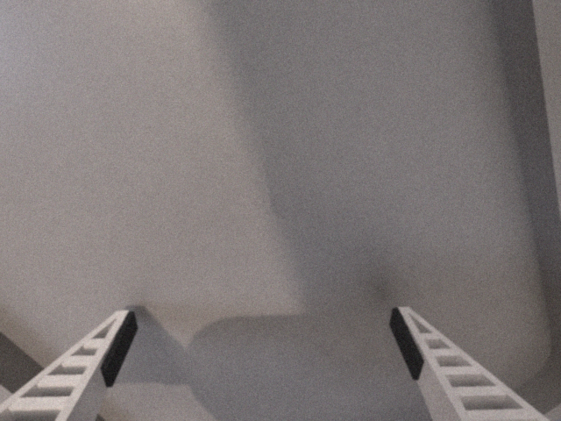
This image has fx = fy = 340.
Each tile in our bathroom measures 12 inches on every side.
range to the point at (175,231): 3.8 inches
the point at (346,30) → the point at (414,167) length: 1.6 inches
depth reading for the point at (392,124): 3.5 inches
